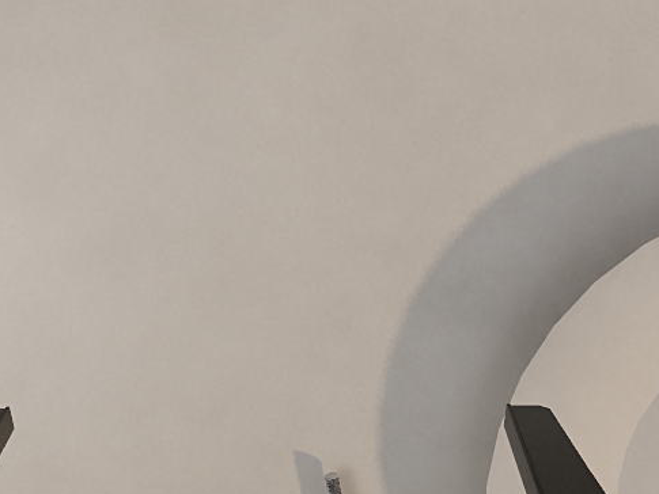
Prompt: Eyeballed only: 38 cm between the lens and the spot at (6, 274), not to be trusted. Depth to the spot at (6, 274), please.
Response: About 21 cm.

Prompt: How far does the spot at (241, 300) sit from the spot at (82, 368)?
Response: Around 5.1 cm, point to point.

